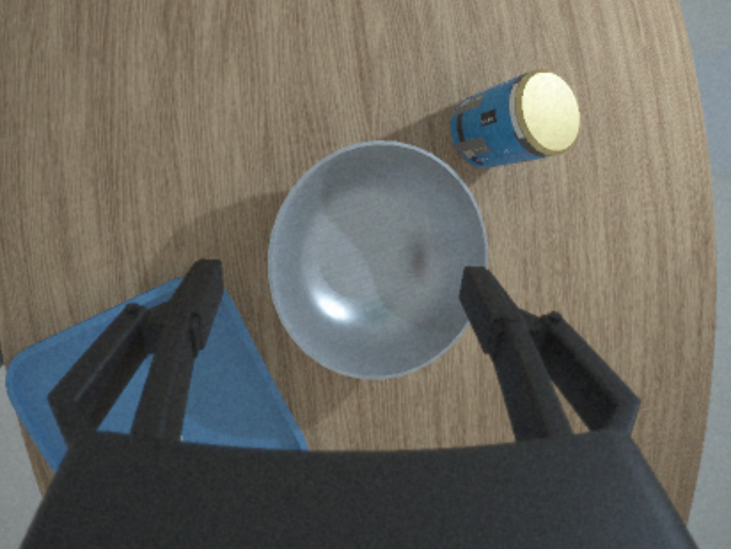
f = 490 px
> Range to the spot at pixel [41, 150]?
323 mm
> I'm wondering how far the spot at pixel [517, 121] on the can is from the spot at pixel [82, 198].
354 mm
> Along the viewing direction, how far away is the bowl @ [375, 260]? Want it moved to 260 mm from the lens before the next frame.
433 mm
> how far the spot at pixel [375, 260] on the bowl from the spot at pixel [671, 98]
529 mm
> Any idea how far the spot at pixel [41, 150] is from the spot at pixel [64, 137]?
23 mm
